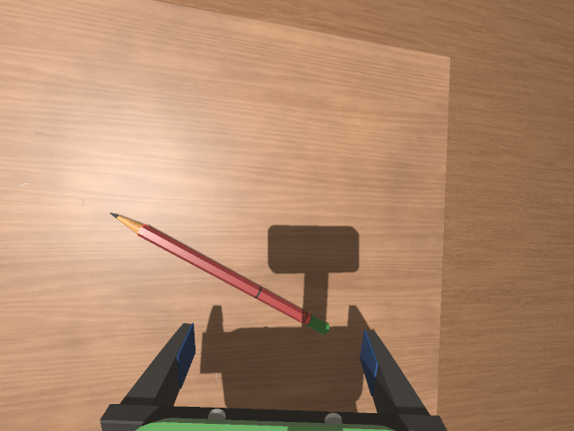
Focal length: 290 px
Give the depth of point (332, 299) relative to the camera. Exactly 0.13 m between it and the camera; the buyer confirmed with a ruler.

0.13 m.

